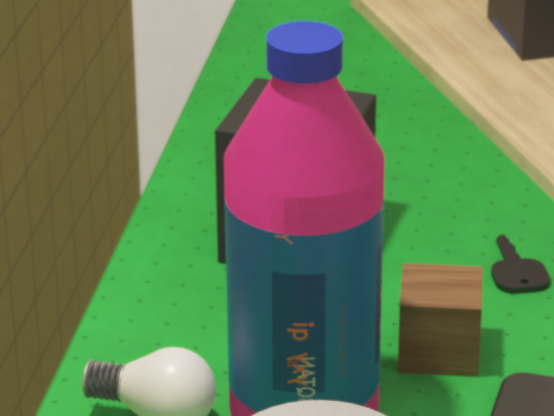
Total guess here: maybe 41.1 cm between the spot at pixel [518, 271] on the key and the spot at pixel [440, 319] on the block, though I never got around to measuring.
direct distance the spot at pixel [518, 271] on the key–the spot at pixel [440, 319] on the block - 9.7 cm.
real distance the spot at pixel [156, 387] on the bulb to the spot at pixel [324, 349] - 7.3 cm.
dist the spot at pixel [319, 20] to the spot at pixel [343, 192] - 44.9 cm.
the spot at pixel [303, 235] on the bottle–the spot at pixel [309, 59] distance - 7.1 cm.
